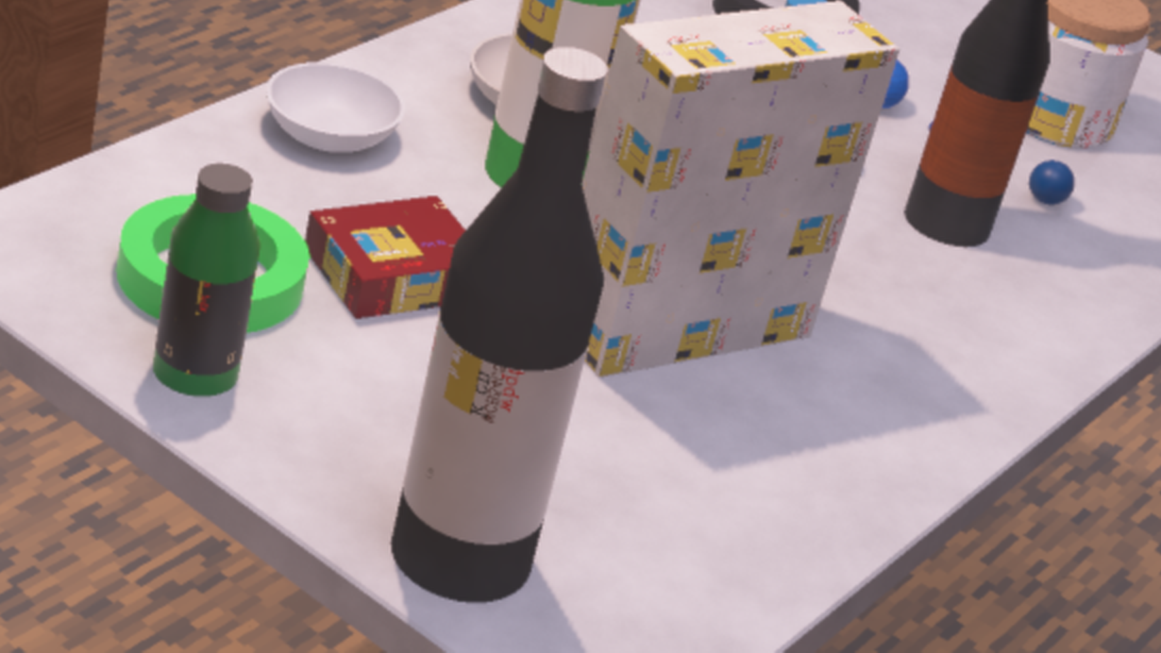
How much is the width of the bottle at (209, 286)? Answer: My estimate is 0.05 m.
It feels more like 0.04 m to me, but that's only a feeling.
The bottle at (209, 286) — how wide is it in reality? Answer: Close to 0.05 m.
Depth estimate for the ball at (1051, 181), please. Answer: I'd say 1.7 m.
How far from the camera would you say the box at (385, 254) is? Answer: It's roughly 1.47 m from the lens.
